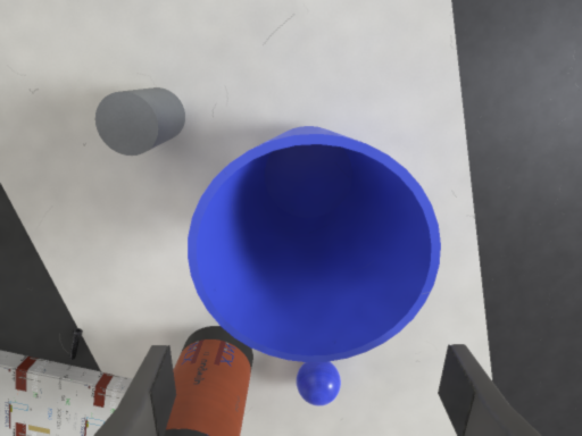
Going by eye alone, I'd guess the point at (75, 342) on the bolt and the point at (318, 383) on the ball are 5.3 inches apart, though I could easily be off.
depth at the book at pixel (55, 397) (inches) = 11.2
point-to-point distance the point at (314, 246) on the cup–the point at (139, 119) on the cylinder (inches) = 4.2
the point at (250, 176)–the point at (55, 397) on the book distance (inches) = 9.2
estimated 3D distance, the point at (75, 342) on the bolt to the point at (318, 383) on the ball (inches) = 6.8
